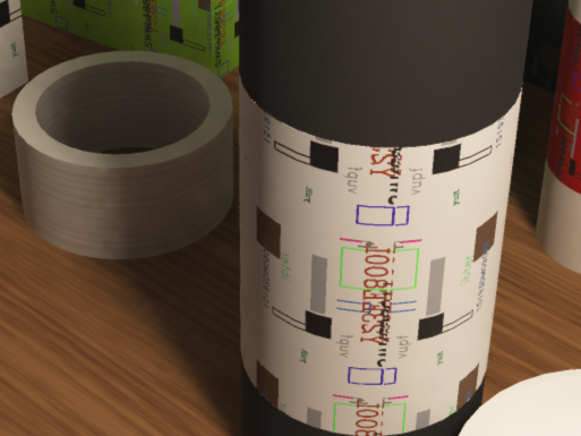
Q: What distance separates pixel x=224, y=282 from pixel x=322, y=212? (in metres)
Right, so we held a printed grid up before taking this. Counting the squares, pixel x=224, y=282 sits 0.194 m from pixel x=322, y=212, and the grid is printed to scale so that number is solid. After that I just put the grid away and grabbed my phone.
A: It's 0.194 m, as stated.
